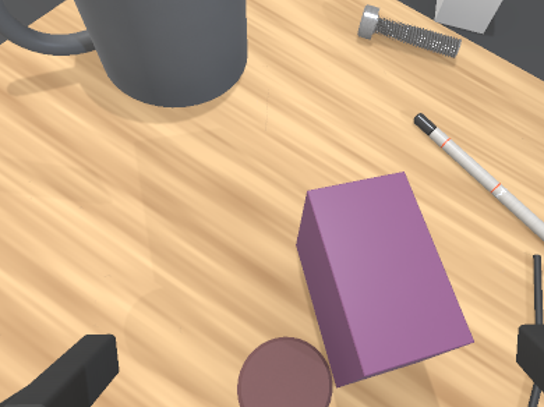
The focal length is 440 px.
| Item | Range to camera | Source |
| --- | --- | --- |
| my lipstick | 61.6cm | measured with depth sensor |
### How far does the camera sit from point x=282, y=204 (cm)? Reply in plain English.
The distance from the camera to point x=282, y=204 is 22cm.

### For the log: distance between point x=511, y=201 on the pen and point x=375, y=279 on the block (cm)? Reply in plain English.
A straight line from point x=511, y=201 on the pen to point x=375, y=279 on the block would be 11.8cm long.

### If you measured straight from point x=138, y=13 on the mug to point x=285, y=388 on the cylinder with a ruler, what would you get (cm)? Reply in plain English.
Going straight from point x=138, y=13 on the mug to point x=285, y=388 on the cylinder covers 15.8cm.

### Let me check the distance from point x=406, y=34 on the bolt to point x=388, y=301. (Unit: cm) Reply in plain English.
The distance from point x=406, y=34 on the bolt to point x=388, y=301 is 18.3cm.

